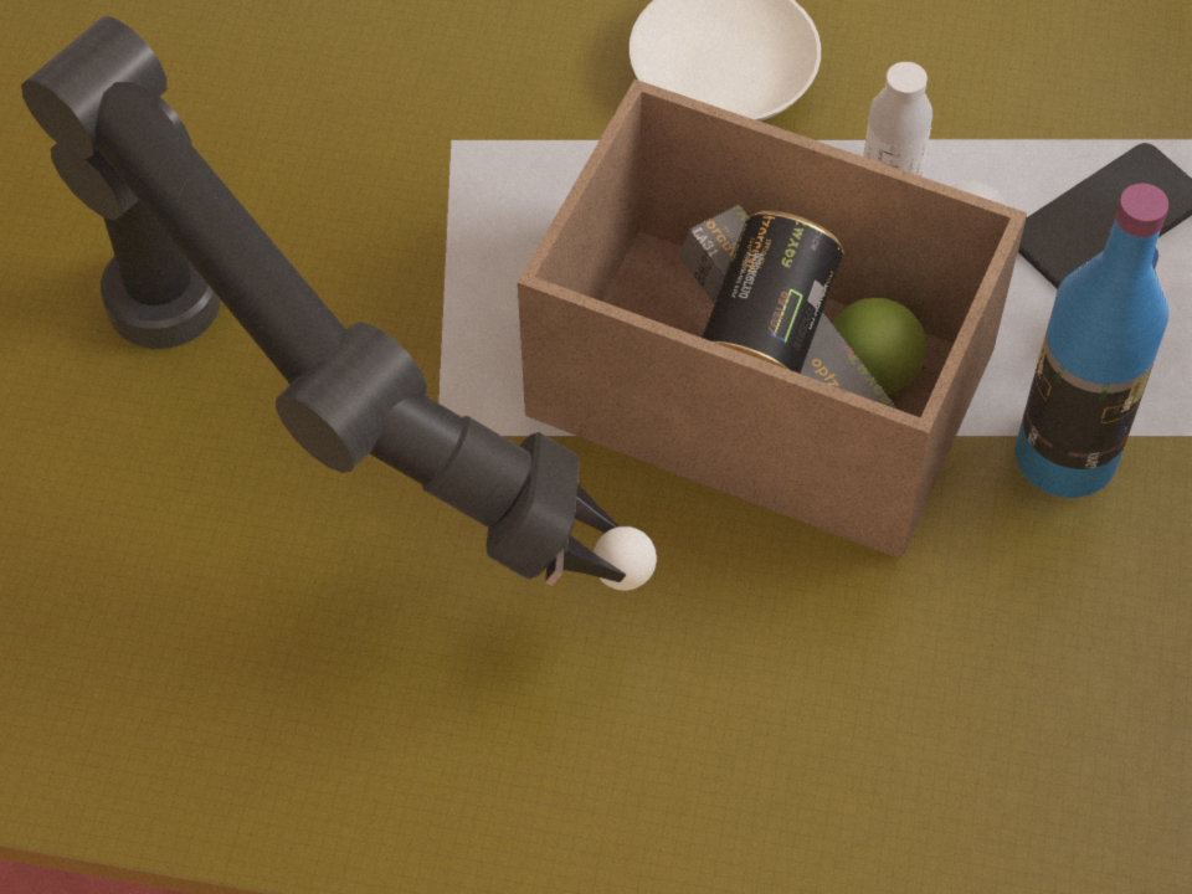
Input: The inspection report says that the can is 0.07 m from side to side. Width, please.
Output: 0.07 m
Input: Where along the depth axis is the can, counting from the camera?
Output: 1.58 m
